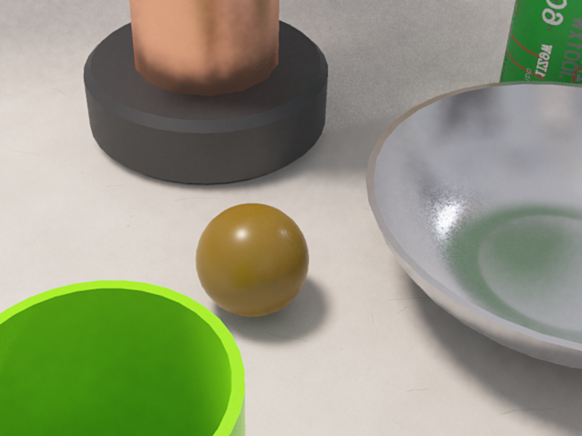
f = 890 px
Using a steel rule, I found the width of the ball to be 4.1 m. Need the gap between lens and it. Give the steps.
4.1 m can't be right, so I'll go by the picture.
Real size ~ 4.1 cm
Edges: (196, 259), (308, 259)
Apparent size = 308 - 196 = 112 px
Distance = focal length * real size / apparent size = 890 * 4.1 / 112 = 32.6 cm
